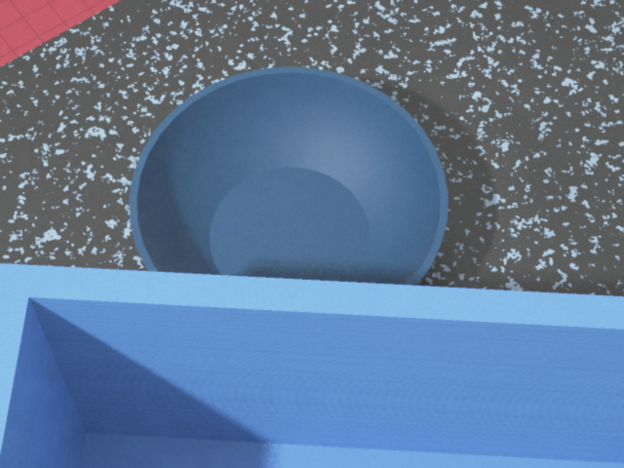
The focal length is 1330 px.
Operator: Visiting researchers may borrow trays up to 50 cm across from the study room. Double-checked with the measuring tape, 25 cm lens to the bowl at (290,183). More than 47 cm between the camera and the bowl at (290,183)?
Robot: nope
